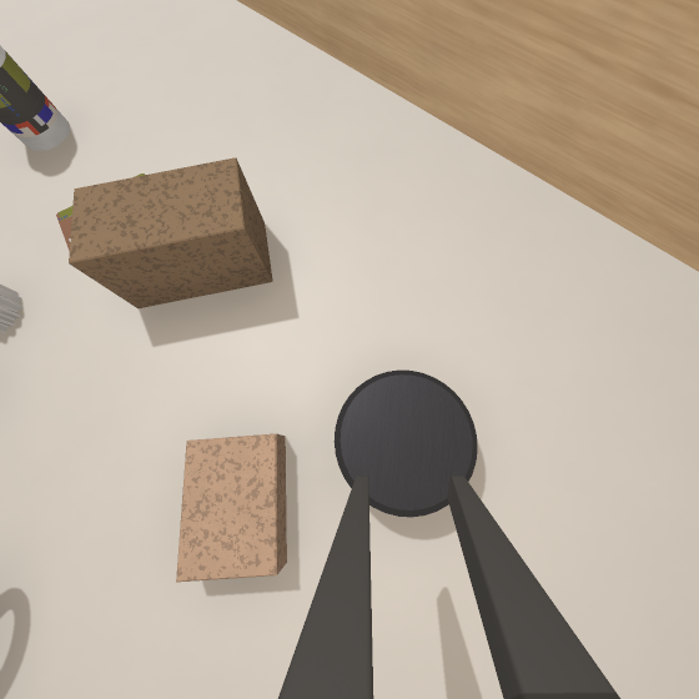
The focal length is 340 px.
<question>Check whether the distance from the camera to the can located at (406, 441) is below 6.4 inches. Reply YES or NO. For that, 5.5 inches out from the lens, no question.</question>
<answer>YES.</answer>
